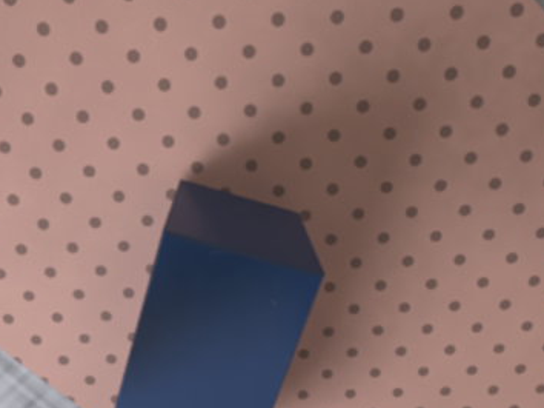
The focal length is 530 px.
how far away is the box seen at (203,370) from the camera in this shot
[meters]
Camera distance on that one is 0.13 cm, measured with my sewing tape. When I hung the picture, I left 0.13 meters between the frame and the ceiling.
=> That 0.13 cm doesn't fit this picture. I'd estimate 0.134 meters.
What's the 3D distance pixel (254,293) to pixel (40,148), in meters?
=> Approx. 0.088 meters
